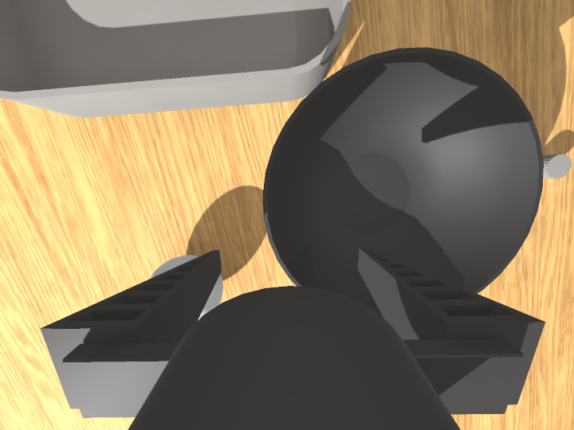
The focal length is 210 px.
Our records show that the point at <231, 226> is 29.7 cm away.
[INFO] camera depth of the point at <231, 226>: 29.7 cm
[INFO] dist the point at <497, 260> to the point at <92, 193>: 50.4 cm
